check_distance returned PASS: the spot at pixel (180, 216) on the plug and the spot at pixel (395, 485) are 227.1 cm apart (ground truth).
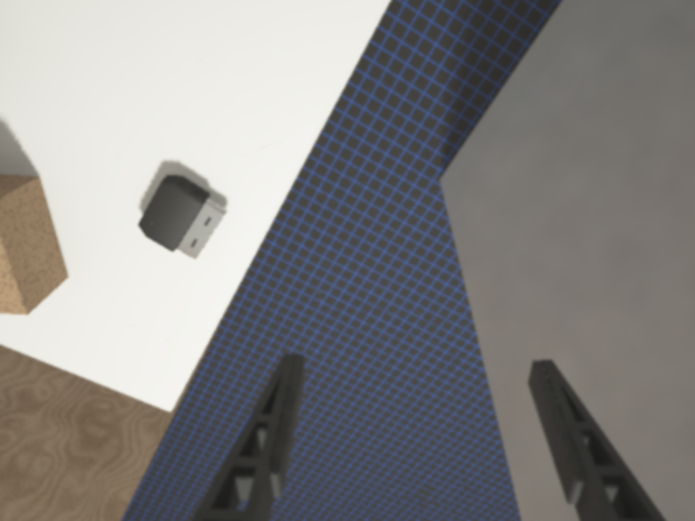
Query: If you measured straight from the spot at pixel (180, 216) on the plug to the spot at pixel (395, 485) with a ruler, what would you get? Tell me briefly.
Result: According to the information above, 227.1 cm.
